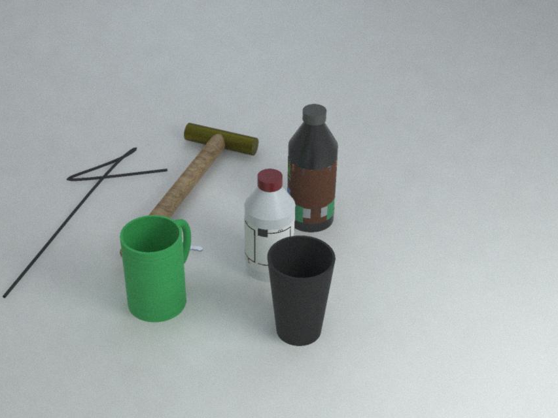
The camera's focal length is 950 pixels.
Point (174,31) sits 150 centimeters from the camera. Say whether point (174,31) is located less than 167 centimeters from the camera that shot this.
yes
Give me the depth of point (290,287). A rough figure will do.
90 centimeters
